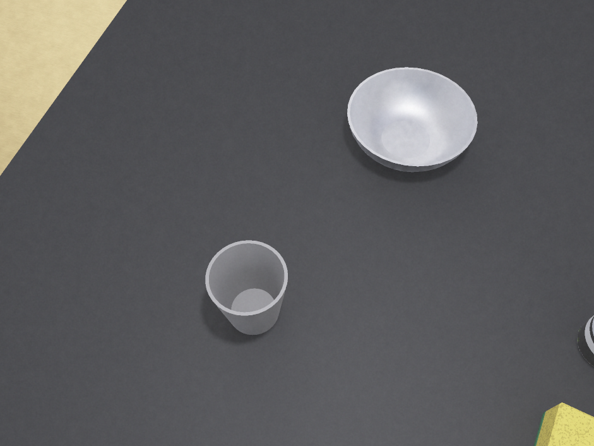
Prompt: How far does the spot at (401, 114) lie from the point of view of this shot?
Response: Approx. 670mm

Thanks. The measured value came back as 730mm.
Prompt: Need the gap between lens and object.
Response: 730mm

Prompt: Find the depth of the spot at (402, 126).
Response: Approx. 721mm

